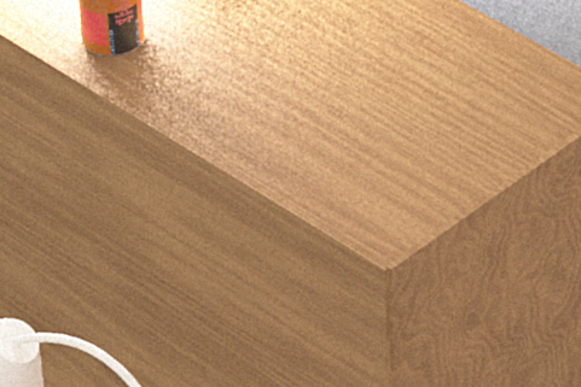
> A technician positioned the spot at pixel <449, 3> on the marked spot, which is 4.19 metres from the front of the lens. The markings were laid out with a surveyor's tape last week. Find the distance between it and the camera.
4.19 metres
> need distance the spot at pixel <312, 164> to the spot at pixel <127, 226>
~0.3 metres
